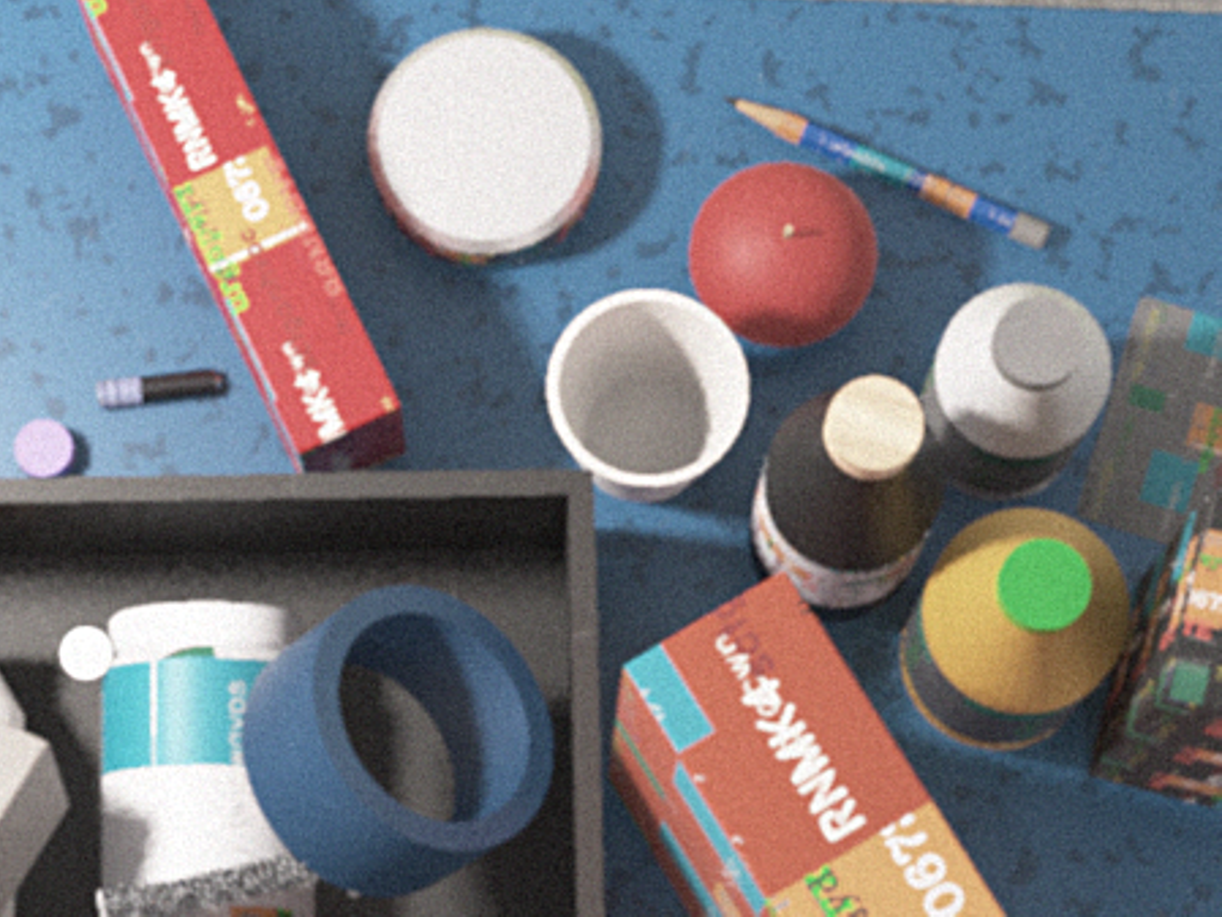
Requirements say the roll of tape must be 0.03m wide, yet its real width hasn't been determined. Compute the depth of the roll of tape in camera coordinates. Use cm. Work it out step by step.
True span ≈ 10.6 cm
Opposite edges: (269, 826), (520, 659)
Span in the image = sqrt((520 - 269)^2 + (826 - 659)^2) = 301 px
Focal length ≈ 4810 px
Depth = focal length * true span / span in the image = 4810 * 10.6 / 301 = 169.4 cm
